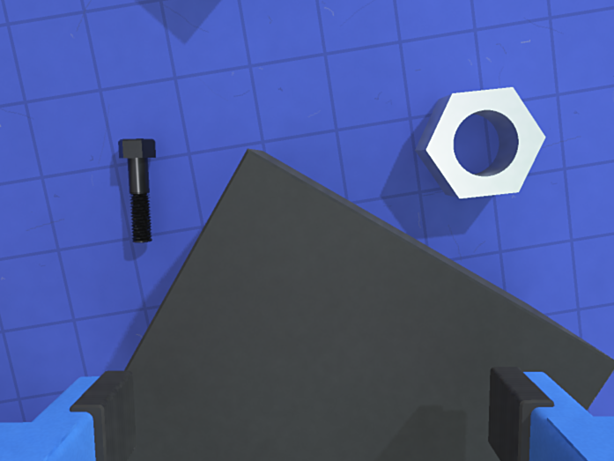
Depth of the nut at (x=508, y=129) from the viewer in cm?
21.1
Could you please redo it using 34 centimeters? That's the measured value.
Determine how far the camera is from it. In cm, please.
34
